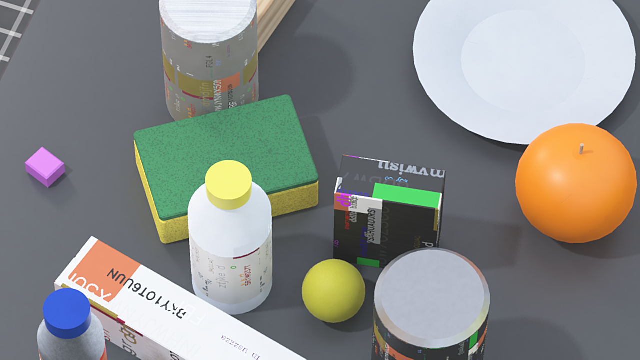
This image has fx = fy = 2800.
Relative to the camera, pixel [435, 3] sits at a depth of 202 cm.
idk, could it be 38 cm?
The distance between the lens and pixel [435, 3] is 202 cm.
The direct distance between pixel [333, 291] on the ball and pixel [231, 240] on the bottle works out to 9 cm.
